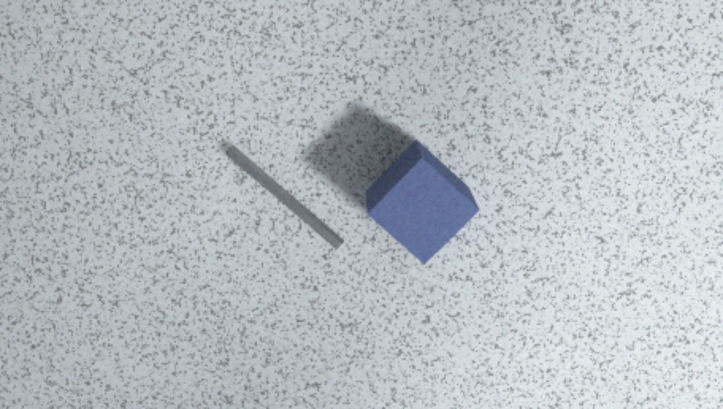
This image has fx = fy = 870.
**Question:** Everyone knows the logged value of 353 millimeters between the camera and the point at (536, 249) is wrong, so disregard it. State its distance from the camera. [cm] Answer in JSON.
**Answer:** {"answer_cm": 48.5}

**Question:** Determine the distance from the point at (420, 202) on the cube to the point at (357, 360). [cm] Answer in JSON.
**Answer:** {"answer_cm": 11.9}

